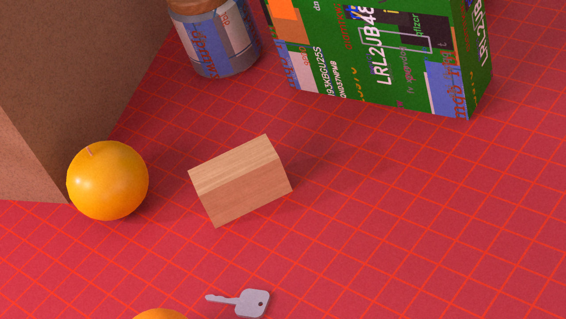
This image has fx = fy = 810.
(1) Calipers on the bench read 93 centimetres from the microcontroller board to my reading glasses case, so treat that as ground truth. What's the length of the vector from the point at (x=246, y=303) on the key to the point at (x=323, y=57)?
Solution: 24.9 centimetres
